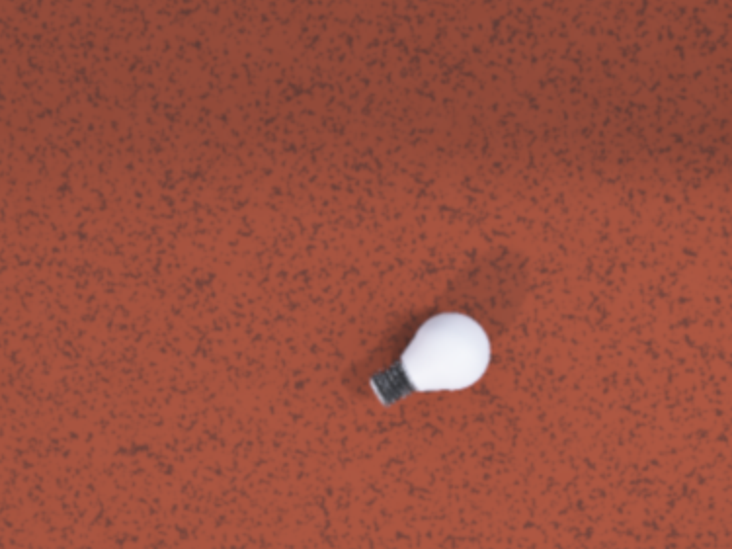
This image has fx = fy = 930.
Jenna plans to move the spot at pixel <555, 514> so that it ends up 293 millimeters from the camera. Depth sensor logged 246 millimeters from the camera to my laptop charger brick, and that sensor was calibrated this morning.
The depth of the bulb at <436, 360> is 327 millimeters.
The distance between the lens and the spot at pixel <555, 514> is 357 millimeters.
